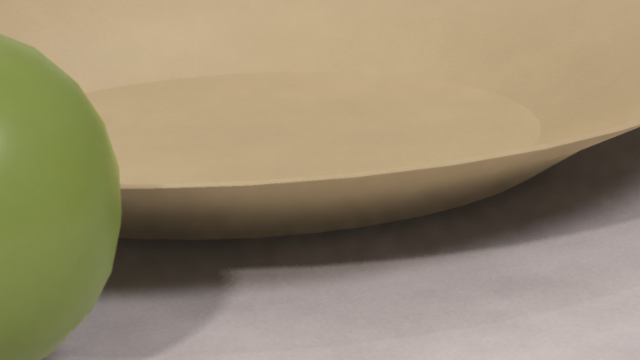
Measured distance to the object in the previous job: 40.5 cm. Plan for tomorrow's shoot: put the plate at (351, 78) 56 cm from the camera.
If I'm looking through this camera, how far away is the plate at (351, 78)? 76.3 cm.
